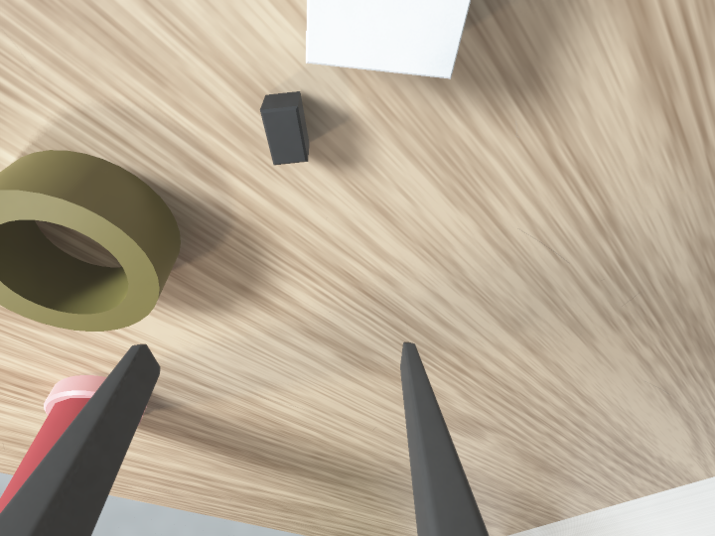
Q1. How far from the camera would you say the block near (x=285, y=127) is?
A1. It's about 0.202 m away.

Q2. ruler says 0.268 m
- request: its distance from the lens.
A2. 0.268 m, as you mentioned.

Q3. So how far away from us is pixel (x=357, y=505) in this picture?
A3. Depth: 0.901 m.

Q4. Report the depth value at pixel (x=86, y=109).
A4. 0.286 m.

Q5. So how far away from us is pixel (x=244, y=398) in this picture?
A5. The camera is 0.563 m from pixel (x=244, y=398).

